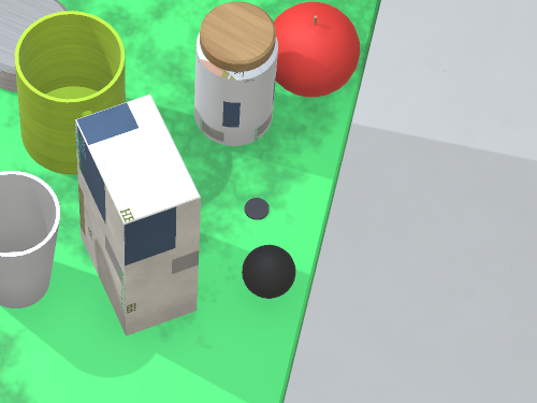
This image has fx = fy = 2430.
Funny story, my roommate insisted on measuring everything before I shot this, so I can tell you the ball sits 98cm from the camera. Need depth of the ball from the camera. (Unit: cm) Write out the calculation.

Distance from the camera = 98.0 cm (as stated)
Answer: 98.0 cm
